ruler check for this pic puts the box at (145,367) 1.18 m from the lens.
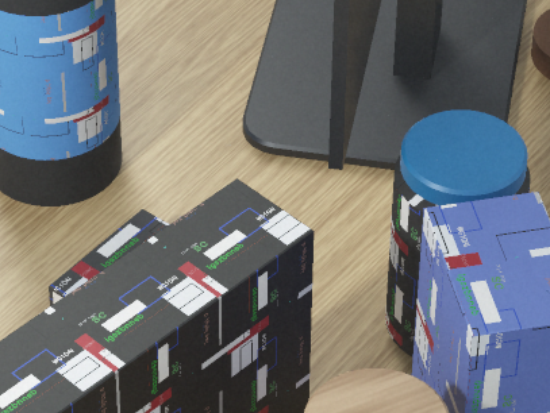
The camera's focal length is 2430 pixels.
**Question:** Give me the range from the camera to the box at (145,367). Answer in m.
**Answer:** 1.18 meters

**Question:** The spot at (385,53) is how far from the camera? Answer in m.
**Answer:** 1.55 meters

